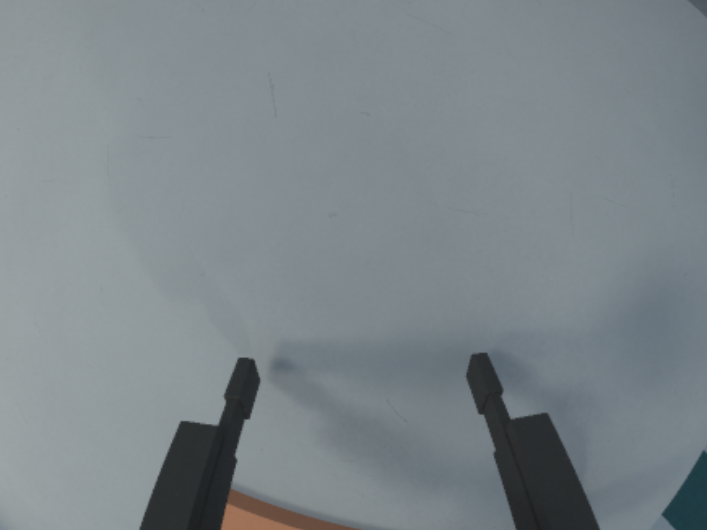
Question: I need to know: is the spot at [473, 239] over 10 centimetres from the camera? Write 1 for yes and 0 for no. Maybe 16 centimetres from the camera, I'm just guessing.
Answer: 1

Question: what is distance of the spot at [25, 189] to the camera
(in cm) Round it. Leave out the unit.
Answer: 12

